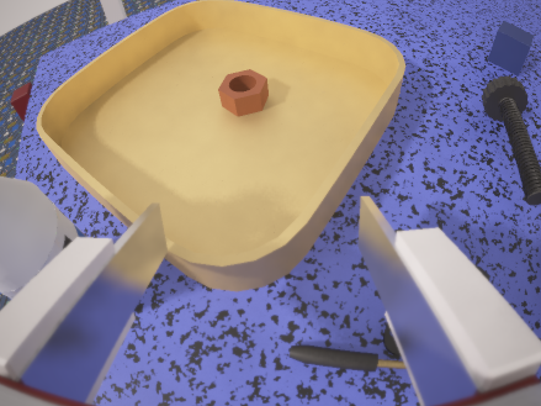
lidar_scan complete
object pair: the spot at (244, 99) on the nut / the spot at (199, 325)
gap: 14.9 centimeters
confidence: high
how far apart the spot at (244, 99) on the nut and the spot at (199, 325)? 14.9 centimeters
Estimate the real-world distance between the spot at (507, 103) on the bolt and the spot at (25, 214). 29.4 centimeters
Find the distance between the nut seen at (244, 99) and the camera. 22.2 centimeters
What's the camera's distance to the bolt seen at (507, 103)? 19.3 centimeters
